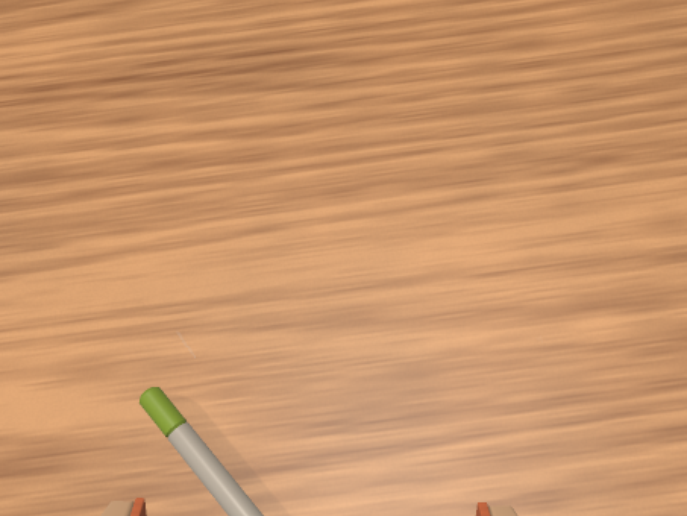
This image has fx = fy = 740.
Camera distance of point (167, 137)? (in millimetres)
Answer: That's 242 millimetres.
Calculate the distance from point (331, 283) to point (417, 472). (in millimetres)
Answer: I'd say 60 millimetres.
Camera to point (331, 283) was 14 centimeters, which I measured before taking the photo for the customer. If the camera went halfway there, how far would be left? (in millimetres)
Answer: It works out to 70 millimetres.
